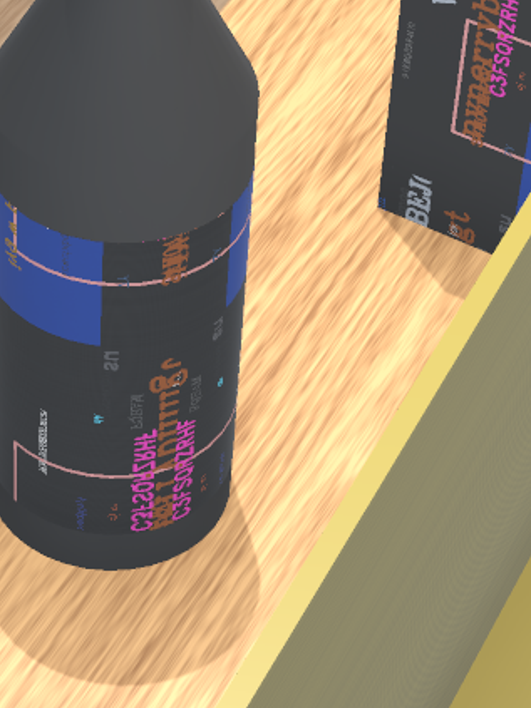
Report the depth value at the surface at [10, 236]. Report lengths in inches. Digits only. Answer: 29.6
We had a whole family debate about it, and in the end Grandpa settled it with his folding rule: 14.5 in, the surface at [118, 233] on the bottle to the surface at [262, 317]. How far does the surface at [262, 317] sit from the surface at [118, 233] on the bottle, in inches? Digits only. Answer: 14.5
